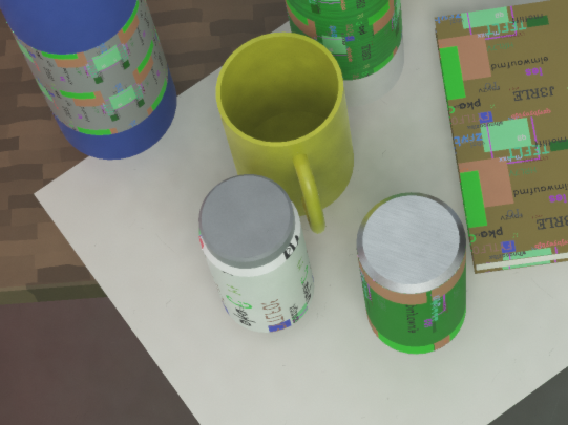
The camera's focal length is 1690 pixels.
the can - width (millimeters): 64
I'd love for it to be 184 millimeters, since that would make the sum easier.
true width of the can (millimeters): 64
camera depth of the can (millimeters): 1009
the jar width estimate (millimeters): 61
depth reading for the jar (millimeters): 1019
